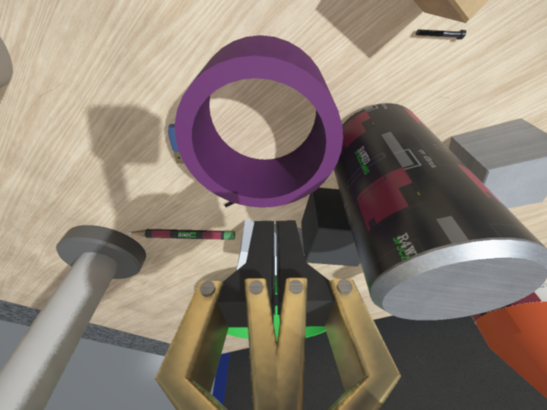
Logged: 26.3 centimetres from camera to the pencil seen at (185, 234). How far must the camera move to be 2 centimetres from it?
Going by the figure you gave, it's 24.3 centimetres.

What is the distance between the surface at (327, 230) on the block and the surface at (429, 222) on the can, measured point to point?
It comes to 9.8 centimetres.

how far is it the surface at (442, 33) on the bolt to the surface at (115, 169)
I get 26.2 centimetres.

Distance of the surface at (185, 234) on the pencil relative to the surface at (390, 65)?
Straight line: 24.3 centimetres.

